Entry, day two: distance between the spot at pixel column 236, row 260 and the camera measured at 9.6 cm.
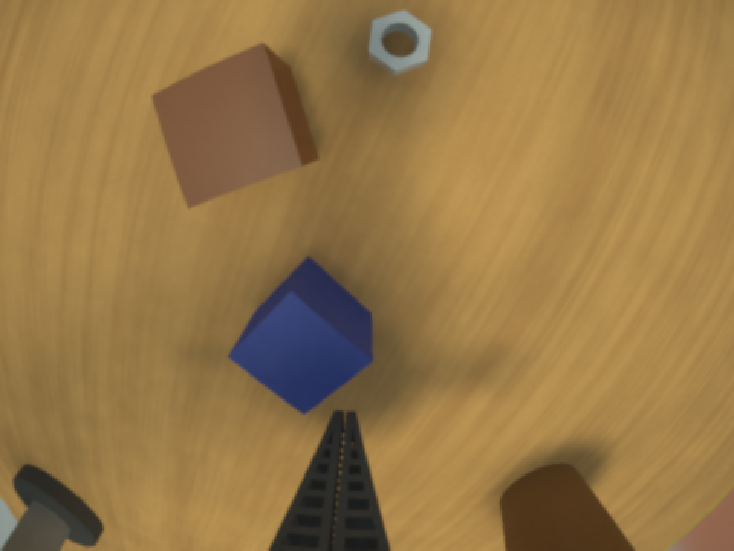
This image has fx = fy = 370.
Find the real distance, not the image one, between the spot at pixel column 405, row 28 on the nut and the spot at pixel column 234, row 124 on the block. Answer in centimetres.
4.6cm
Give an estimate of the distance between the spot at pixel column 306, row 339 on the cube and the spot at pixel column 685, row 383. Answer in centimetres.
16.5cm
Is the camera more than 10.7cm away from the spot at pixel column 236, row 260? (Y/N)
N
